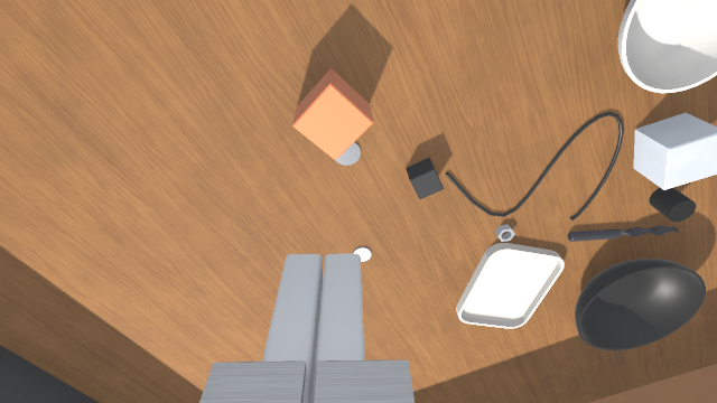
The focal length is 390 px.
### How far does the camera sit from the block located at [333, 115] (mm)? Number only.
290

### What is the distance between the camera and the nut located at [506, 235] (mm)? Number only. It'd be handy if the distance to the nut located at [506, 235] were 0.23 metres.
416

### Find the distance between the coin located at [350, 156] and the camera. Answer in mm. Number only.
356

